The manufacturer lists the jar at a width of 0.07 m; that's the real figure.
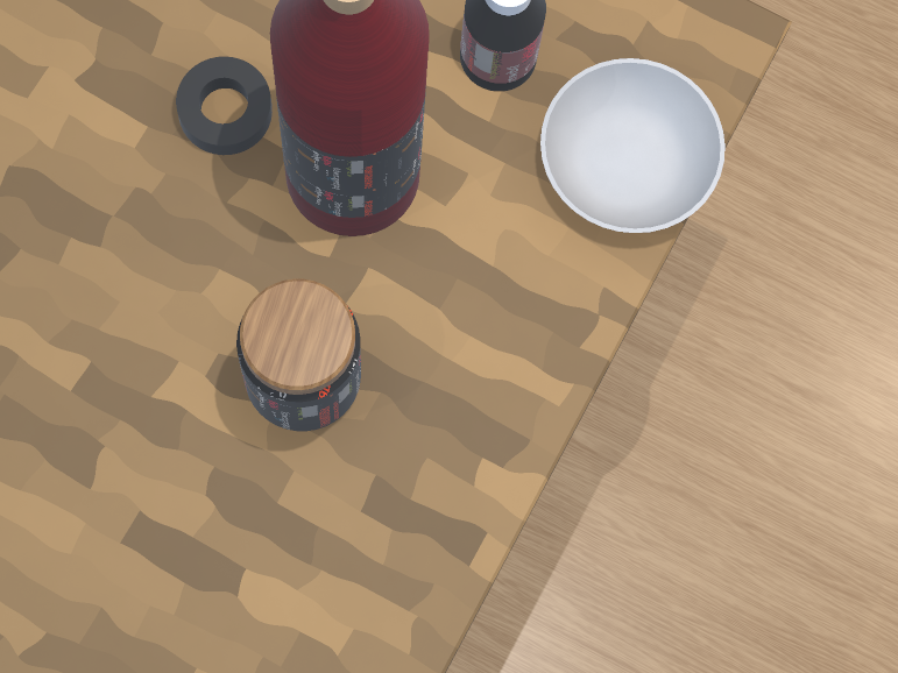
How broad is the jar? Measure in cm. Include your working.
True size = 7.0 cm (given)
So the width is 7.0 cm.
